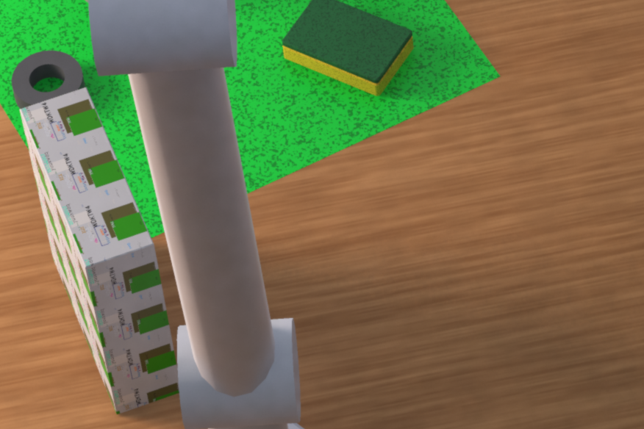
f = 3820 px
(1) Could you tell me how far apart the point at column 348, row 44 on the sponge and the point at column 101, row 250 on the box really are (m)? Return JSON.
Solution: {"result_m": 0.44}
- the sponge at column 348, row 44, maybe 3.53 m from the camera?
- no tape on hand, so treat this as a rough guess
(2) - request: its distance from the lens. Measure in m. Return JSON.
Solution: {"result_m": 3.37}
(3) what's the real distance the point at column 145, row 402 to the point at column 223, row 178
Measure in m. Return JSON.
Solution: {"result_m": 0.56}
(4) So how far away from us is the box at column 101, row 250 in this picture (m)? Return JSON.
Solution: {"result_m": 3.02}
